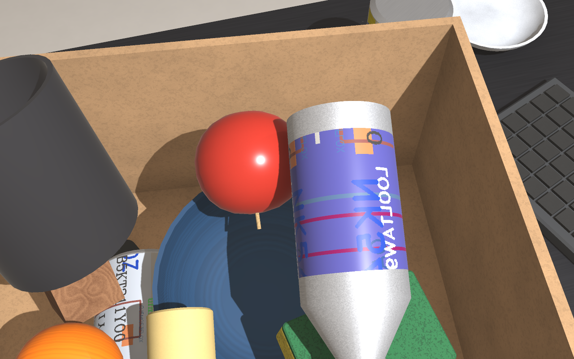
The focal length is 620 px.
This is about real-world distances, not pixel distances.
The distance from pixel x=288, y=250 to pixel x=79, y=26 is 149.2 cm.
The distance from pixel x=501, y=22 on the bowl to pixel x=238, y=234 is 38 cm.
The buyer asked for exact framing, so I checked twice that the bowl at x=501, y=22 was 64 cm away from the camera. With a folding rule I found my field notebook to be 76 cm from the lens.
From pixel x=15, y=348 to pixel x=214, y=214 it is 18.7 cm.
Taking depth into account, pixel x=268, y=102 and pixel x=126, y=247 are 16.9 cm apart.
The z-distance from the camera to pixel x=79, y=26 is 173.9 cm.
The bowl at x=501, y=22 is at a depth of 64 cm.
